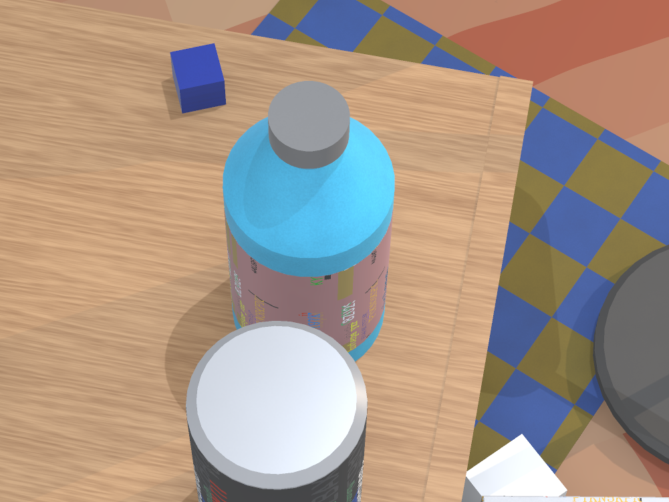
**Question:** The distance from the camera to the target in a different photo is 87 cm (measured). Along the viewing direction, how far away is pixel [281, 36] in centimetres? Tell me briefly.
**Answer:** Pixel [281, 36] is at a depth of 132.3 cm.

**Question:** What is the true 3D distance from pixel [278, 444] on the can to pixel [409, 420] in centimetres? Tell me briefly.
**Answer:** A straight line from pixel [278, 444] on the can to pixel [409, 420] would be 14.6 cm long.

